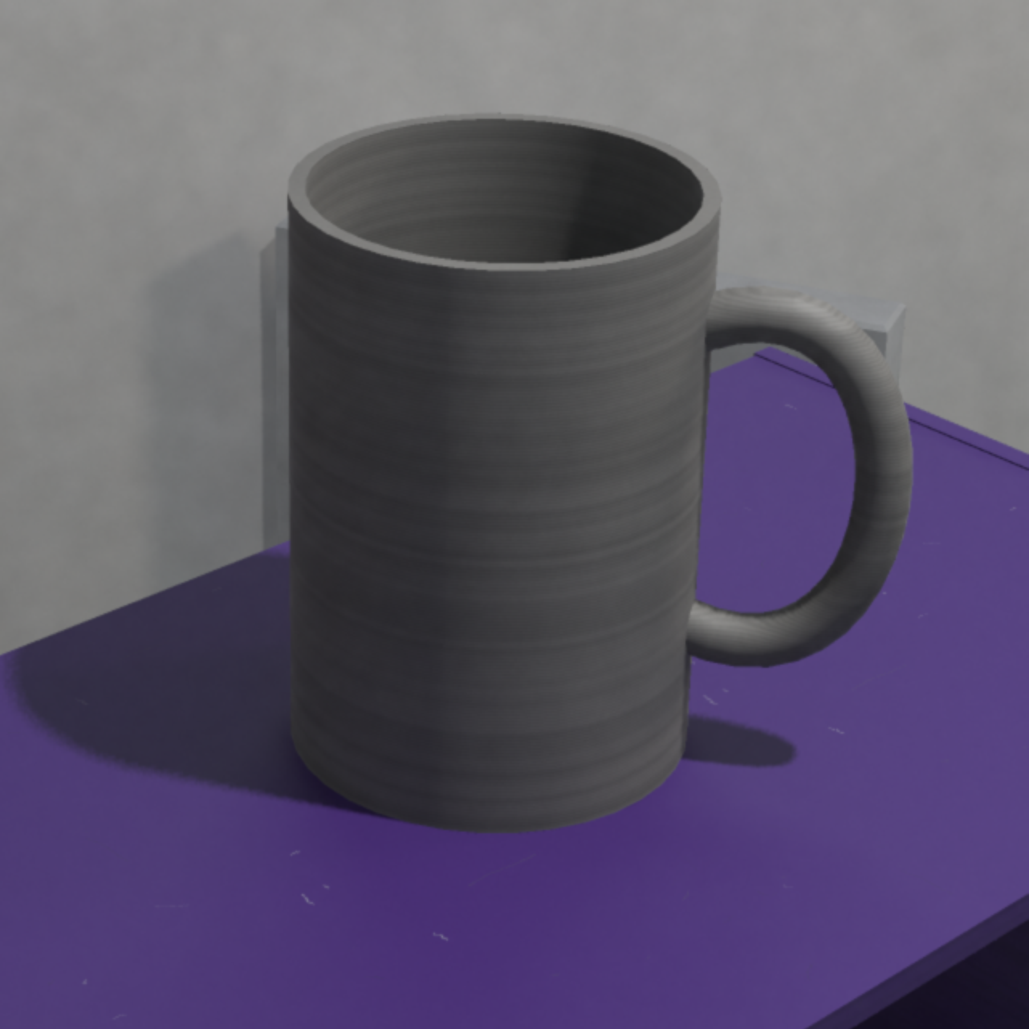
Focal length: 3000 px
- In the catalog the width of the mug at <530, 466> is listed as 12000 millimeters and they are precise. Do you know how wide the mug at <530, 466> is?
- About 108 millimeters, going by the photo. Is 12000 millimeters a typo?
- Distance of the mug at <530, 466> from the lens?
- 497 millimeters.
